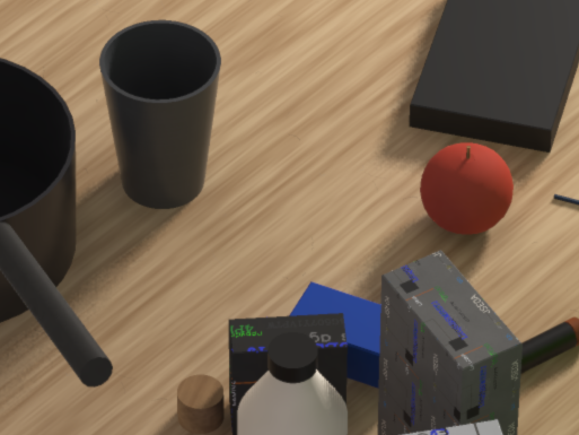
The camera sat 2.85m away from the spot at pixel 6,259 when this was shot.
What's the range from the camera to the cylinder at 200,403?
Approx. 2.86m.
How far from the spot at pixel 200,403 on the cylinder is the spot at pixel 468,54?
Approx. 0.38m.
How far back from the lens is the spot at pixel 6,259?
2.85m.
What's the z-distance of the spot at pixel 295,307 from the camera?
Approx. 2.91m.
